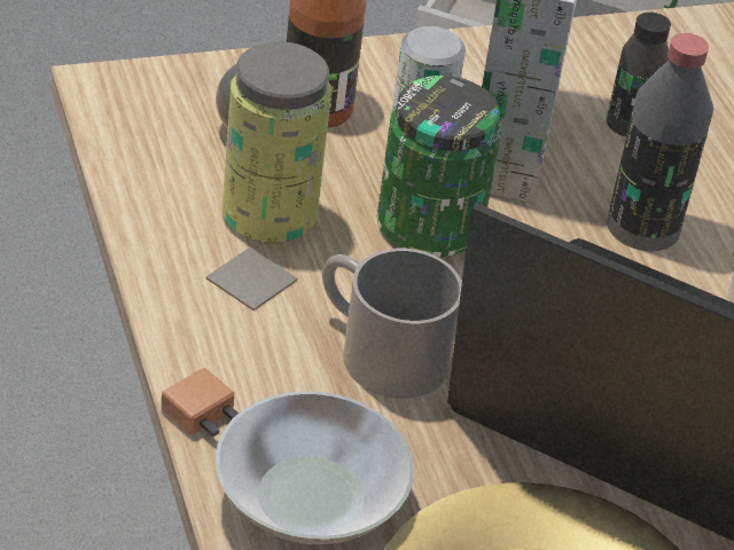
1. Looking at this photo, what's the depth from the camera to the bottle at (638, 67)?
5.8 ft
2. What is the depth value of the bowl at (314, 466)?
4.9 ft
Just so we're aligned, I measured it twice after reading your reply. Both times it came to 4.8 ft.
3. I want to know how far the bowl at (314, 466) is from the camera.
4.8 ft
